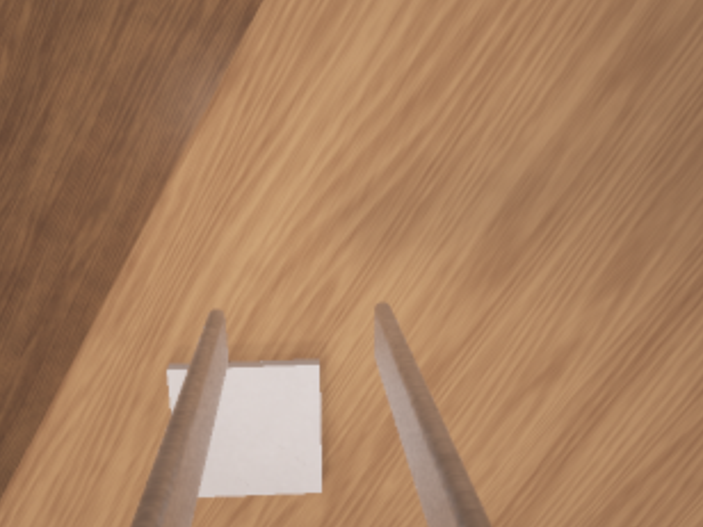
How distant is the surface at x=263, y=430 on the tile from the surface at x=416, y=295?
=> 78 mm.
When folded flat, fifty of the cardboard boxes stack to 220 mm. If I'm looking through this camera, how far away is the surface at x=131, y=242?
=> 848 mm.
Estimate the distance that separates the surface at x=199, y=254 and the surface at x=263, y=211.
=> 28 mm.
